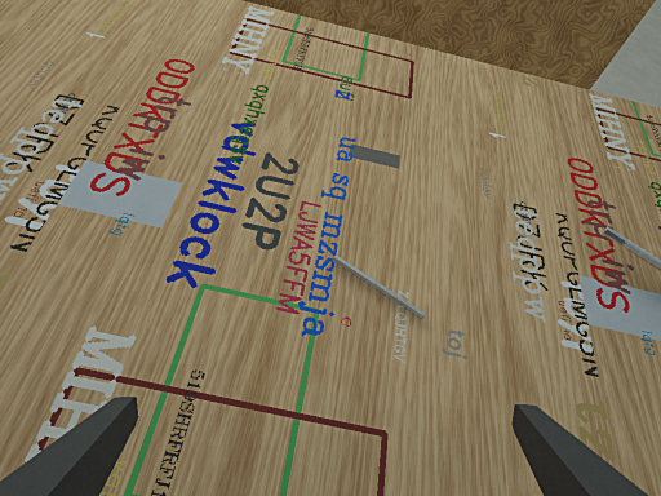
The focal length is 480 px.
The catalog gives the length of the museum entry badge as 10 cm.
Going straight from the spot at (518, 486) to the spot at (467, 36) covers 60 cm.
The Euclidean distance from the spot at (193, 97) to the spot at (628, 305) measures 23 cm.
